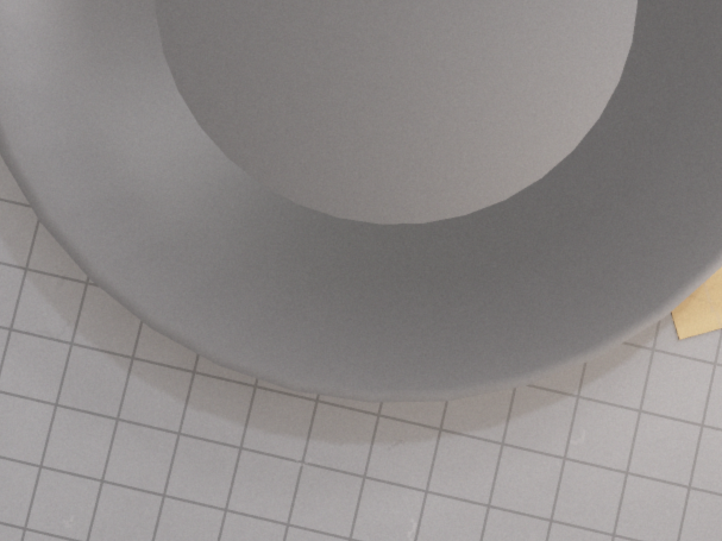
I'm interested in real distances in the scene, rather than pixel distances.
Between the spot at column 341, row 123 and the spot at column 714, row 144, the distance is 0.084 metres.
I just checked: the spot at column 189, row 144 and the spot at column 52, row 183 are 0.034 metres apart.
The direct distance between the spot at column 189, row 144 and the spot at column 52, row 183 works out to 0.034 metres.
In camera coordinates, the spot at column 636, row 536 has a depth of 0.493 metres.
